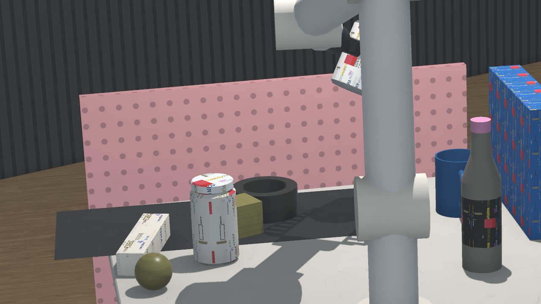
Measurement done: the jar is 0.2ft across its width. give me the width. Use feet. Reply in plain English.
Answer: 0.2ft wide.
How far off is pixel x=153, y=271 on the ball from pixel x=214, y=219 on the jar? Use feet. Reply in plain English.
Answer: I get 0.4ft.
